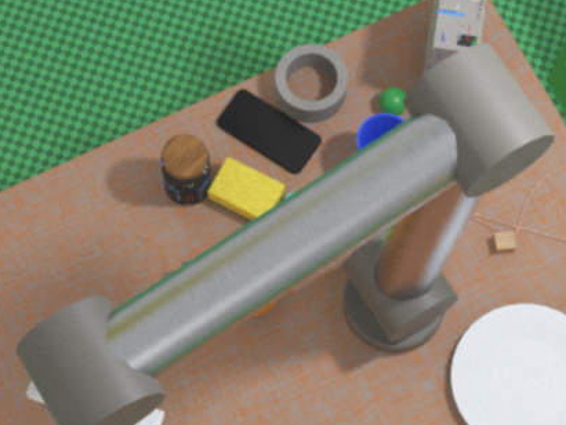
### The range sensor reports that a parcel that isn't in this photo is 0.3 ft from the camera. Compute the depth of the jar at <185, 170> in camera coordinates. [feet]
The depth is 7.1 ft.

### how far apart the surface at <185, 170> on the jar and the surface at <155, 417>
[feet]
That's roughly 1.6 ft.

